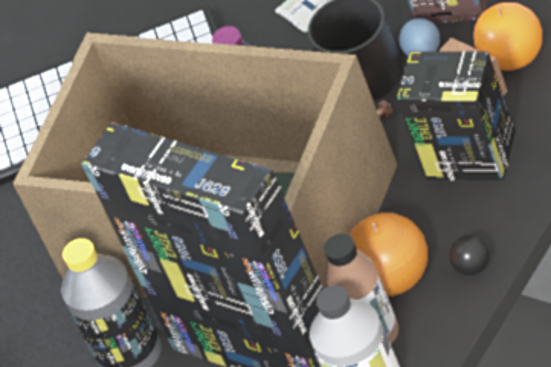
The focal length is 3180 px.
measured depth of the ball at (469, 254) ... 3.12 meters
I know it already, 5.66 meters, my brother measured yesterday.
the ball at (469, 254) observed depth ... 5.66 meters
